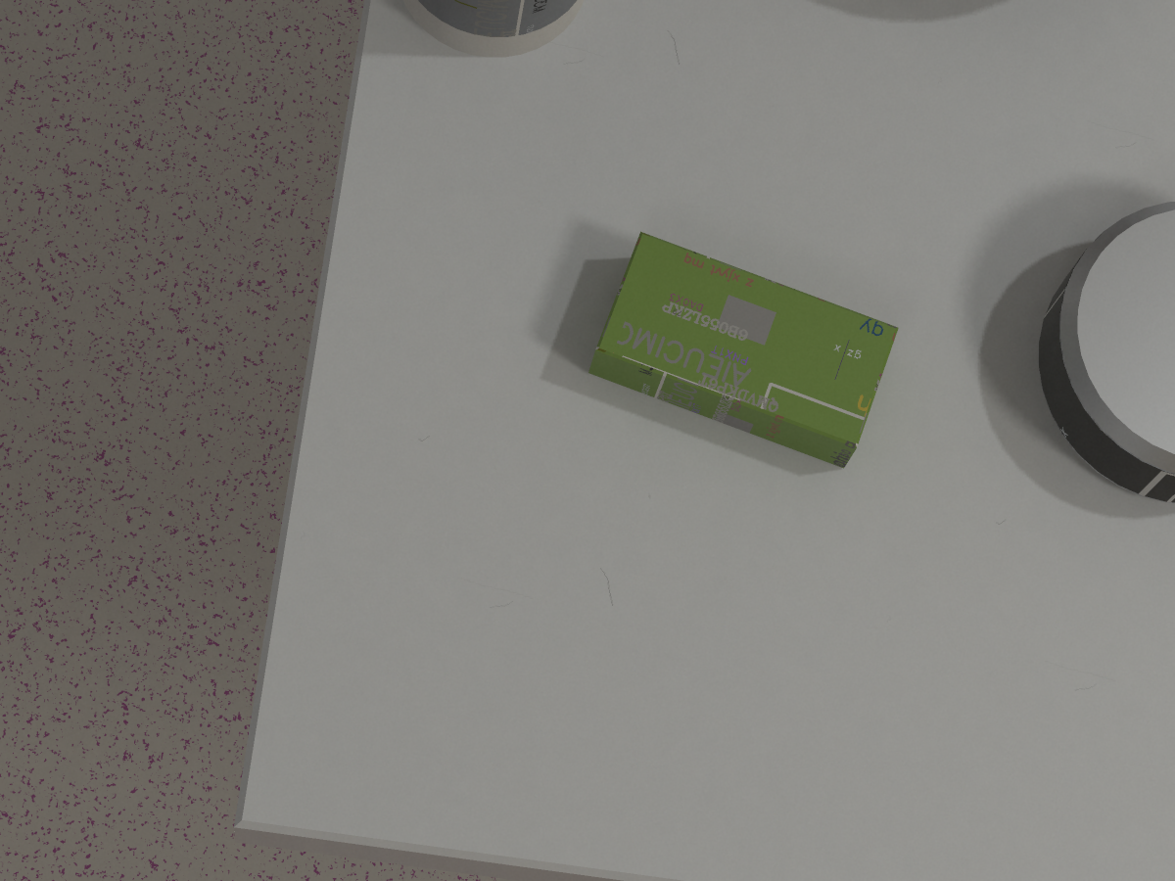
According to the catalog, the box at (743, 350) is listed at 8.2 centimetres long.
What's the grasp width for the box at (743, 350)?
4.5 centimetres
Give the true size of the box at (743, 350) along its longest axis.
That's given as 8.2 centimetres.
